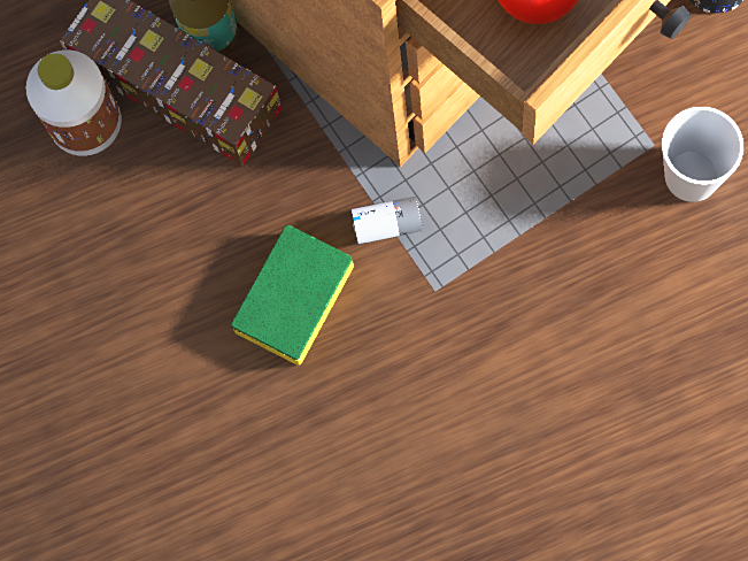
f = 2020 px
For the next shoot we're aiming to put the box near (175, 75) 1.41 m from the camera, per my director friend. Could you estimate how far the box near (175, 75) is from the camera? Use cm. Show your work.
Actual size ≈ 20.5 cm
Endpoints: (77, 17), (267, 130)
Apparent size = √((267 − 77)² + (130 − 17)²) = 221 px
Depth = focal length × actual size ÷ apparent size = 2020 × 20.5 ÷ 221 = 187.4 cm
